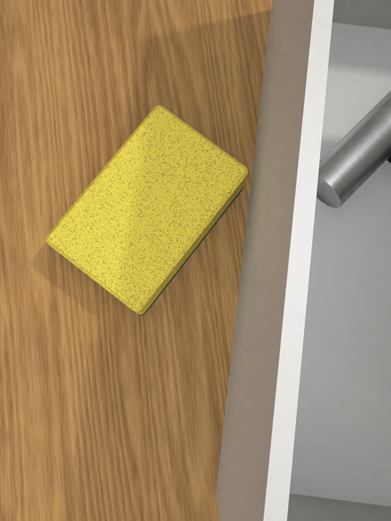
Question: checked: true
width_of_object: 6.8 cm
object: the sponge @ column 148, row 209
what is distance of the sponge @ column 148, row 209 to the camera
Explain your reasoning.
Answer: True span: about 6.8 cm (given)
Edge pixels: (101, 170), (198, 245)
Apparent span = sqrt((198 - 101)^2 + (245 - 170)^2) = 123 px
Focal length: about 530 px
Distance = focal length * true span / apparent span = 530 * 6.8 / 123 = 29.3 cm
